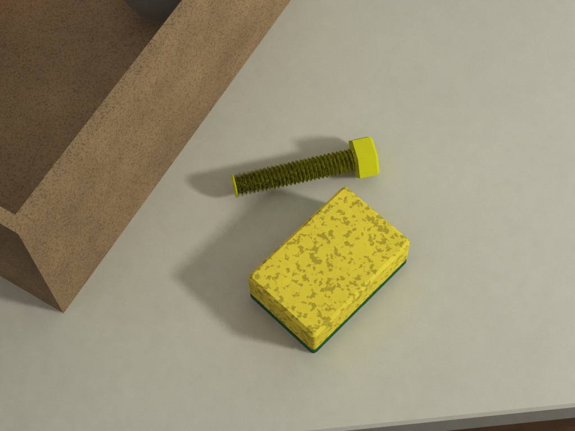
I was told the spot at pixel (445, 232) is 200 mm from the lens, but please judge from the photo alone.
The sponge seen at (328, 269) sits 663 mm from the camera.
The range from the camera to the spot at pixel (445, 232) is 707 mm.
